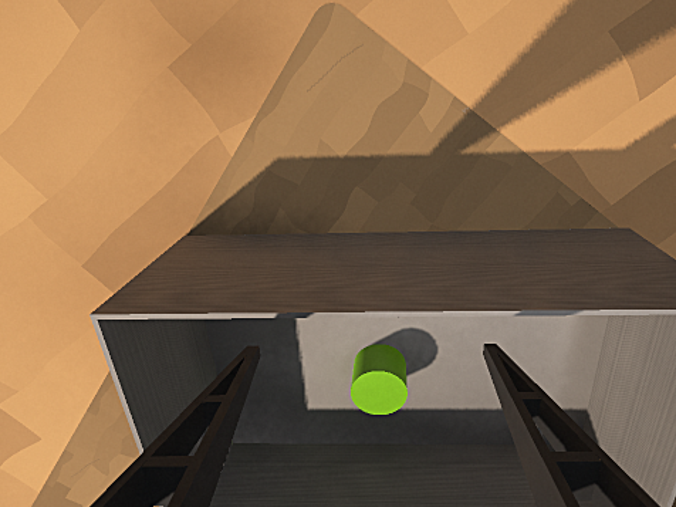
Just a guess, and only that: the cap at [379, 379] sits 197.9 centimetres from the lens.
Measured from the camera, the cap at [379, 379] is 21.7 centimetres away.
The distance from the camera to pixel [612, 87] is 16.8 centimetres.
